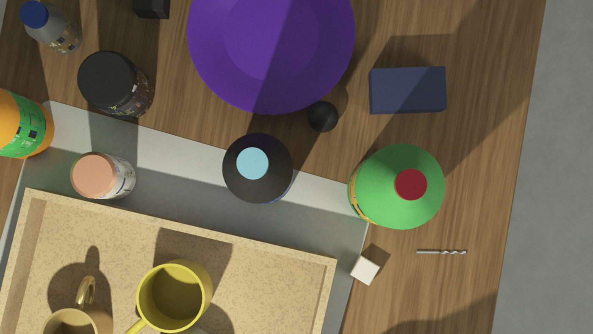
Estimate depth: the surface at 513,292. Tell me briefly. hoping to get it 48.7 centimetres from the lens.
Estimated at 211.8 centimetres.
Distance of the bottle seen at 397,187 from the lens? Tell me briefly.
88 centimetres or so.
